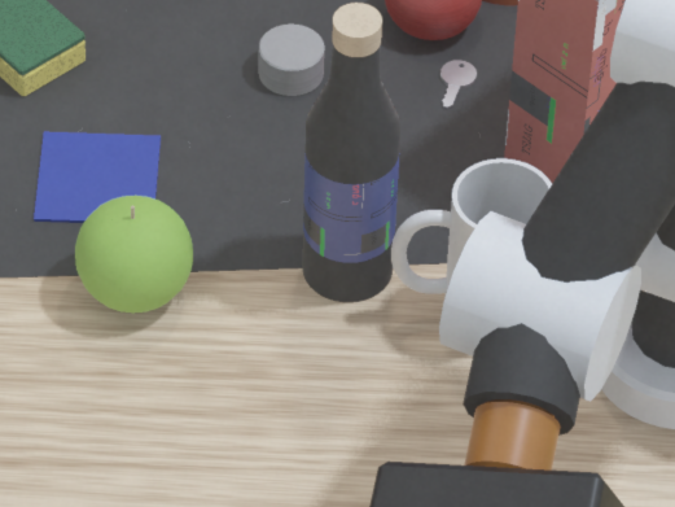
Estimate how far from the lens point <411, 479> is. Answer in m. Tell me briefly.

Measured from the camera, point <411, 479> is 1.96 m away.

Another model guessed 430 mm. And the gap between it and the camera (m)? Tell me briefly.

Point <411, 479> is at a depth of 1.96 m.

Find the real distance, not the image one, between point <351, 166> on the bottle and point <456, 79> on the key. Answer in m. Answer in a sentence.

The vector from point <351, 166> on the bottle to point <456, 79> on the key has a length of 0.25 m.

